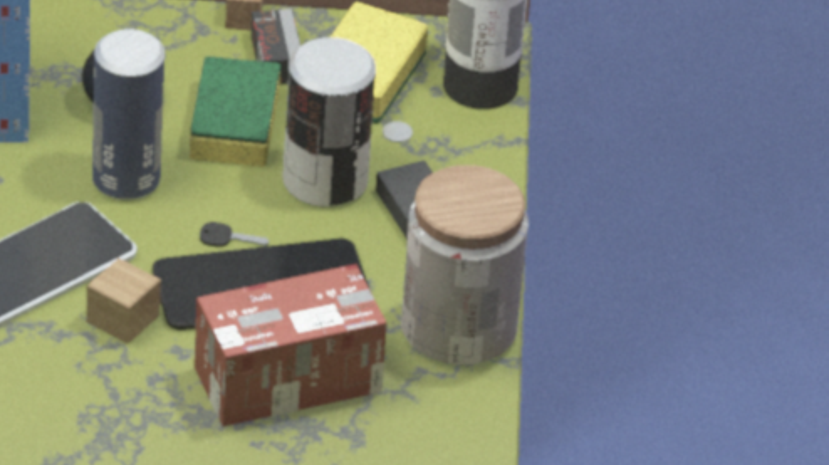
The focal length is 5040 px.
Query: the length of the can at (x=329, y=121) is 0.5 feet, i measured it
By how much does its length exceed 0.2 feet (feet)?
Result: Going by the figure you gave, it's 0.3 feet.
